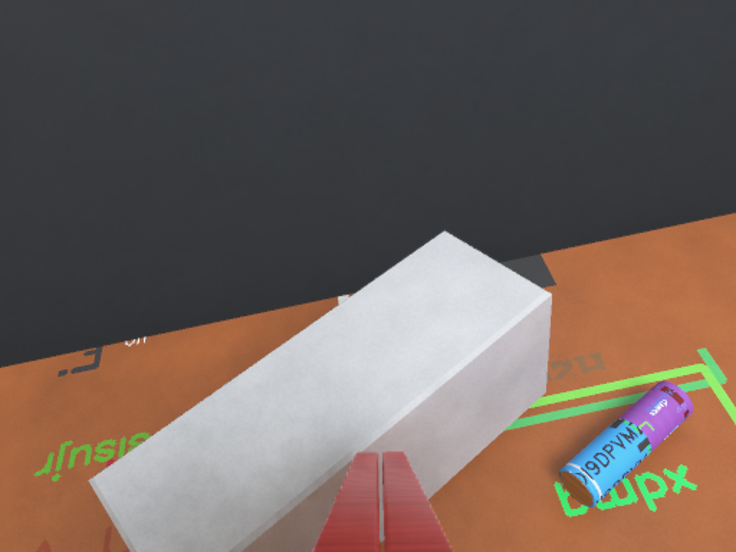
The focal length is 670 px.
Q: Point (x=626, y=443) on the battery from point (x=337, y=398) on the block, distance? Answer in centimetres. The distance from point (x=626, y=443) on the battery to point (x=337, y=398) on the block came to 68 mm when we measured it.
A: 6.8 cm
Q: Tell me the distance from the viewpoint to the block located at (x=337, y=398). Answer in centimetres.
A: 13.8 cm
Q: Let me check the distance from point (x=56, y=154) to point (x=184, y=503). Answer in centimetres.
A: 36.5 cm
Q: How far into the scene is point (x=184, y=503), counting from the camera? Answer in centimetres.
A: 12.5 cm
